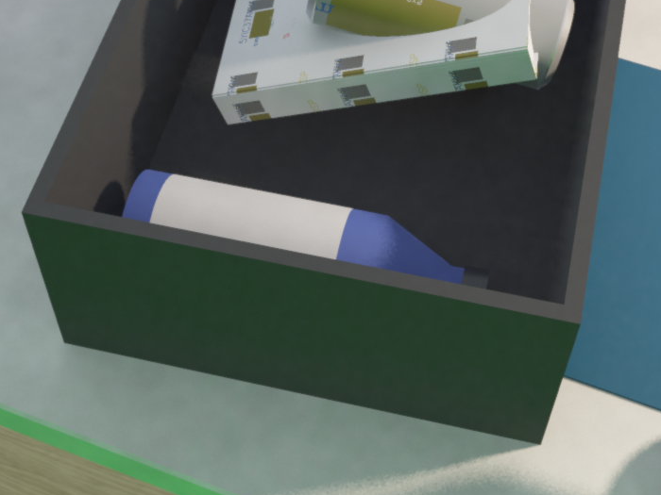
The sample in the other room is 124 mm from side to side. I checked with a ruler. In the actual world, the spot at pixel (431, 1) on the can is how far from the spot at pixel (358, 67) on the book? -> ~50 mm
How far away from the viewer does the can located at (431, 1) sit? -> It's 642 mm away.
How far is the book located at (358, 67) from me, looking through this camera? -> I'd estimate 650 mm.
